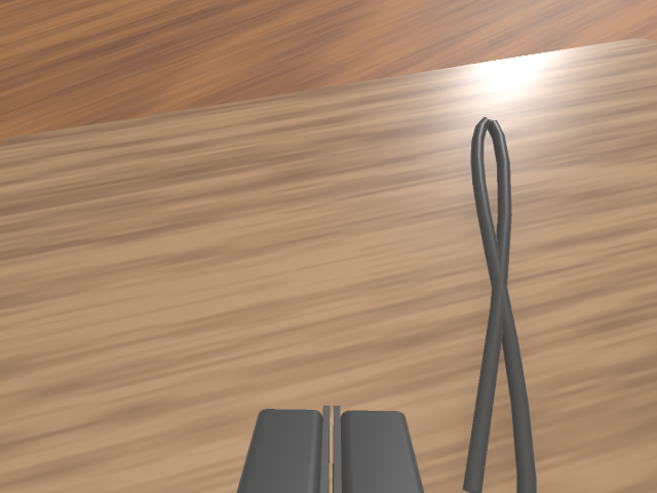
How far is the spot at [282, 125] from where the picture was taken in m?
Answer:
Approx. 0.226 meters
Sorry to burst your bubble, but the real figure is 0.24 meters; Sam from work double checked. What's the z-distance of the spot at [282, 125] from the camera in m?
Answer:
0.24 meters
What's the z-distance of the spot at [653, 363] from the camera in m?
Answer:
Approx. 0.178 meters
